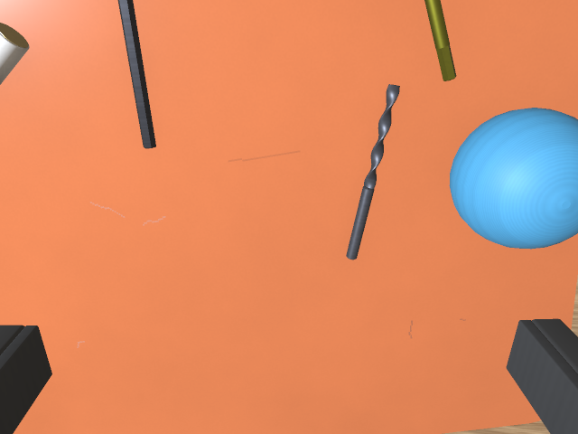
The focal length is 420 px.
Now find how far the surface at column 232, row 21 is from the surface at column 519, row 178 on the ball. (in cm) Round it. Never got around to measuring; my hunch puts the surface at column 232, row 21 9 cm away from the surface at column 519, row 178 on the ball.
Estimated: 10 cm.

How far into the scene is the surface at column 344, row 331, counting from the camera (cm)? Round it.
18 cm, roughly.

